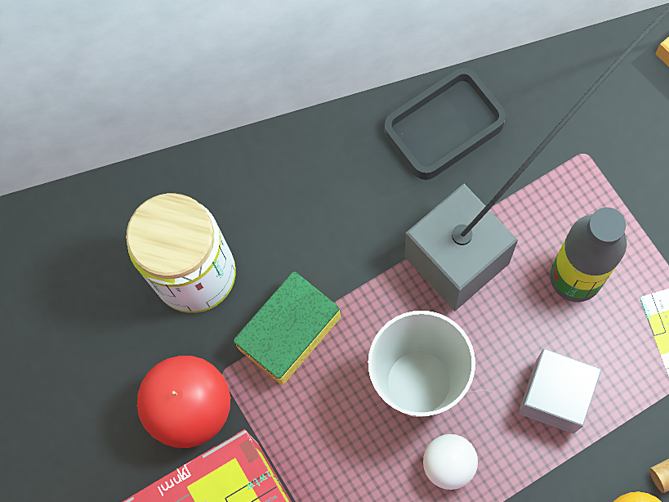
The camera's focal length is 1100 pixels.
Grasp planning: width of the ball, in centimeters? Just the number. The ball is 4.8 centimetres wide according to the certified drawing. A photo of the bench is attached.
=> 4.8
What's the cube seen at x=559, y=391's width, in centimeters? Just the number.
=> 5.7
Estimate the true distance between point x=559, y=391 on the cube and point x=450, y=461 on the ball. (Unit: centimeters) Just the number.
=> 11.6
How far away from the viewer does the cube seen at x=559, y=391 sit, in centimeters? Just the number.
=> 97.7
